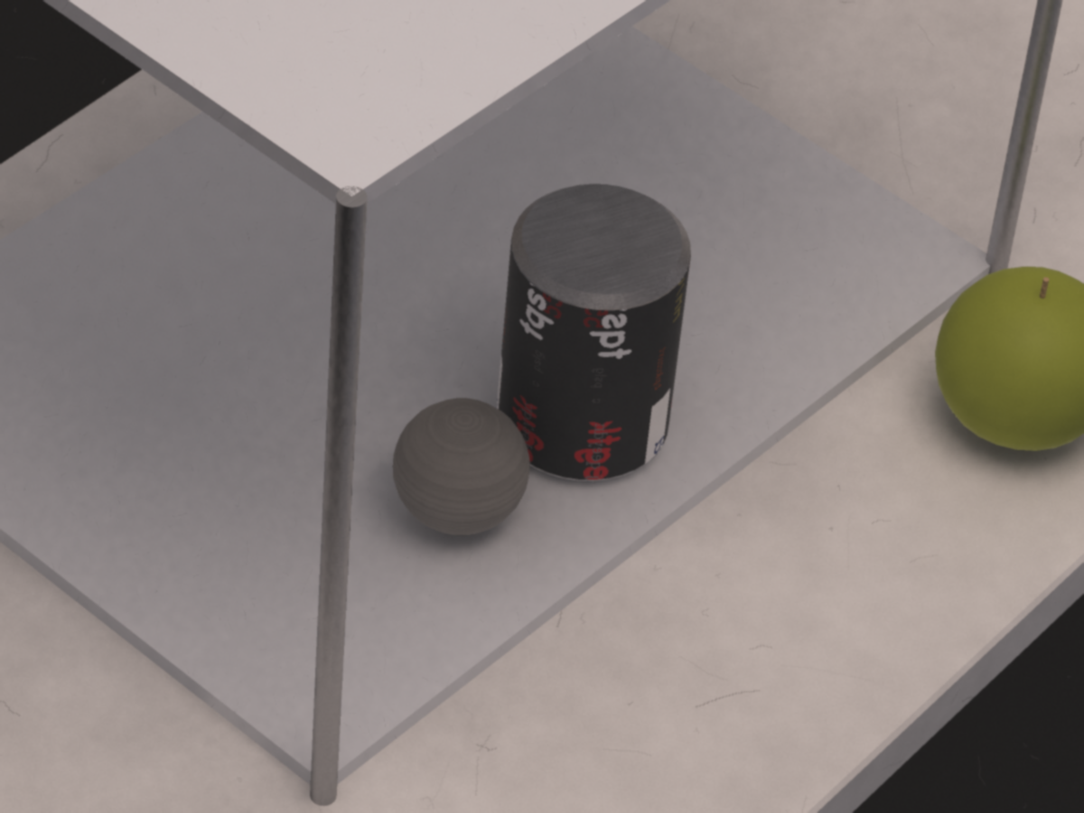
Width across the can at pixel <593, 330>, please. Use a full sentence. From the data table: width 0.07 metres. The width across the can at pixel <593, 330> works out to 0.07 metres.
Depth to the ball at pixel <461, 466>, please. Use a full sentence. The distance from the camera to the ball at pixel <461, 466> is 1.6 metres.
